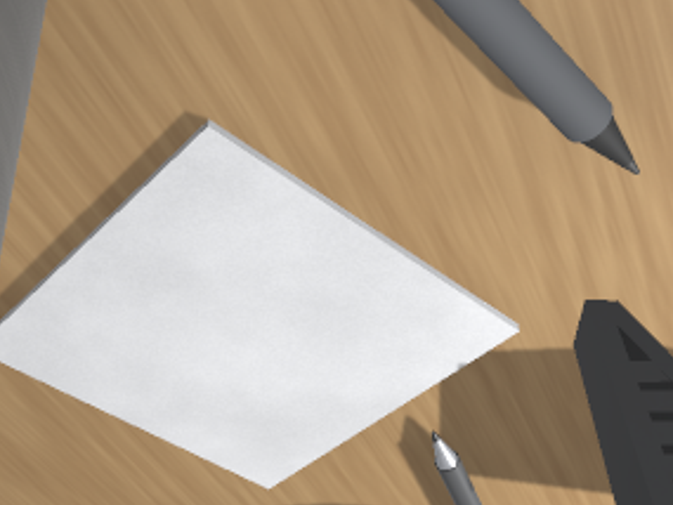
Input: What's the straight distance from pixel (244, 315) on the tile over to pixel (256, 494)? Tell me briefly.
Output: ~8.4 centimetres
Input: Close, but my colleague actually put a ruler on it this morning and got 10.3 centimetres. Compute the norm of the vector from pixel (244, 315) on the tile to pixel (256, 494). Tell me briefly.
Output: I get 10.3 centimetres.
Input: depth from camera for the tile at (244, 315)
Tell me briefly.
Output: That's 28.4 centimetres.
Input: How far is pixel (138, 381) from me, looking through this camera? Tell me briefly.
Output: Depth: 30.7 centimetres.
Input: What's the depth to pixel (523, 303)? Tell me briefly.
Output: That's 28.6 centimetres.
